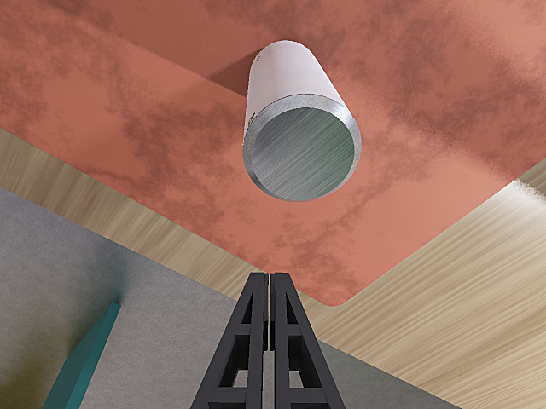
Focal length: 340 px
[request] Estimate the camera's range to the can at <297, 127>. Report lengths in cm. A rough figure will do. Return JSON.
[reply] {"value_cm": 14}
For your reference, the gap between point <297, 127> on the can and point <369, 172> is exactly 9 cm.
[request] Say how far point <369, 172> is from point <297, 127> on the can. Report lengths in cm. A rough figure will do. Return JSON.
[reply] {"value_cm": 9}
